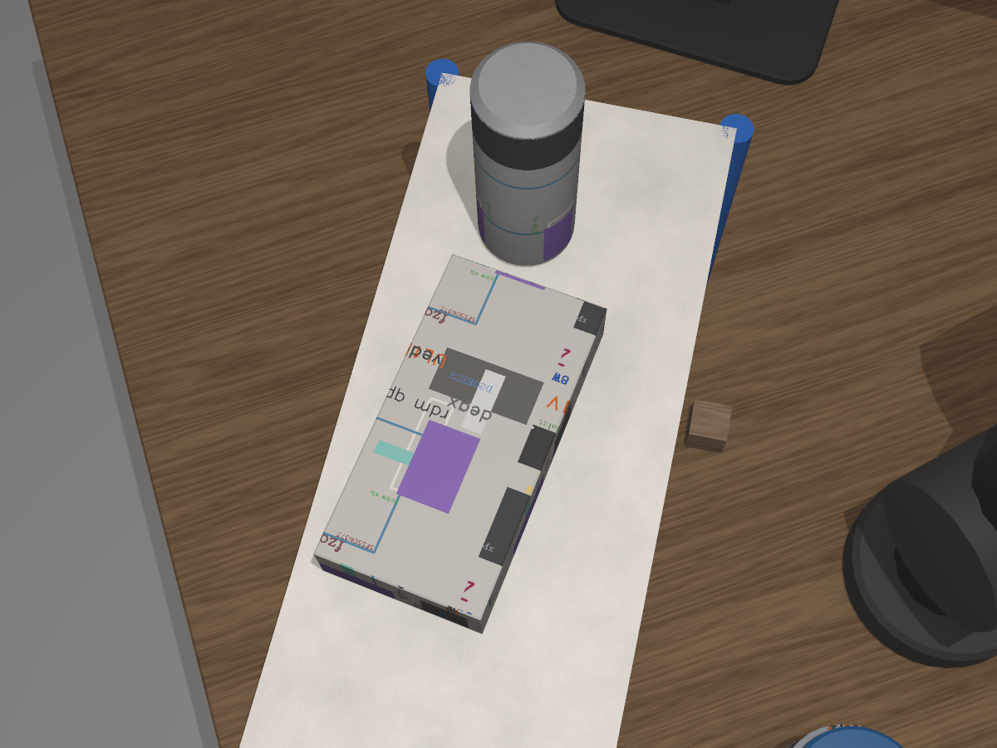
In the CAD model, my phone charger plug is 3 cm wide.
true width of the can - 5 cm.
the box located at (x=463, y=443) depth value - 63 cm.
